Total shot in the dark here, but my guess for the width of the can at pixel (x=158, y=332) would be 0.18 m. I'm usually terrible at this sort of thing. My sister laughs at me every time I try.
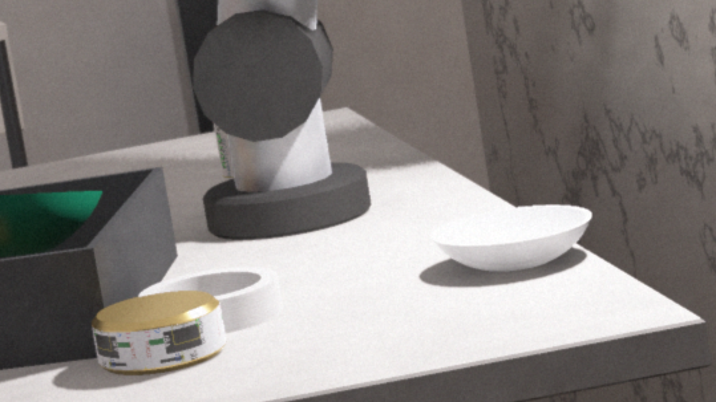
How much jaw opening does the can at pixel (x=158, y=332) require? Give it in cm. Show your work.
Depth ≈ 131.5 cm
Endpoints: (96, 344), (222, 321)
Apparent size = √((222 - 96)² + (344 - 321)²) = 128 px
Focal length ≈ 2040 px
Real size = depth × apparent size / focal length = 131.5 × 128 / 2040 = 8.3 cm
